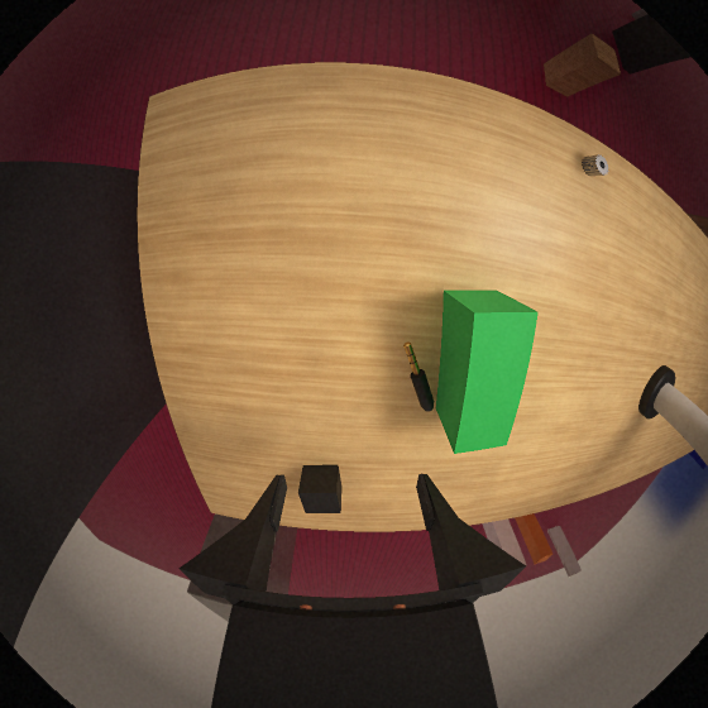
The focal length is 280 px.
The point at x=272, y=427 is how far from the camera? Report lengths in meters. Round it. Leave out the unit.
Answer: 0.27
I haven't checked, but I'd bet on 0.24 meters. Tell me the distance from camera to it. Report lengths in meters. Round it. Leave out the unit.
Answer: 0.27
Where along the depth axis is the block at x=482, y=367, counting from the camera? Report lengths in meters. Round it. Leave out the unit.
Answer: 0.17
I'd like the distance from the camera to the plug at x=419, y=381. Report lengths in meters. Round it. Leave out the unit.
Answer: 0.23
